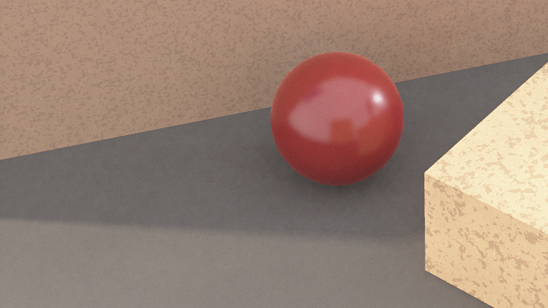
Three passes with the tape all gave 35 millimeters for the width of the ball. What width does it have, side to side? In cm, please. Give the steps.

Real span = 3.5 cm (your figure)
There's nothing to calculate: the width is 3.5 cm.
